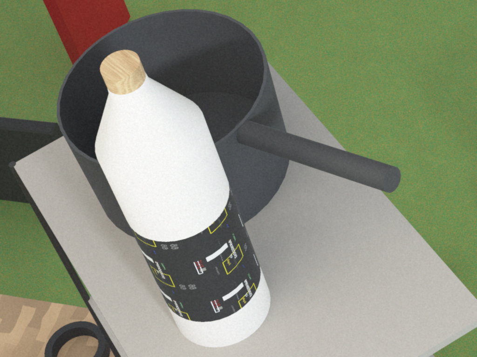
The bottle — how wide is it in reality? 86 millimeters
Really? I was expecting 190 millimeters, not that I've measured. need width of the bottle 86 millimeters
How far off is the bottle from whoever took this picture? 1055 millimeters
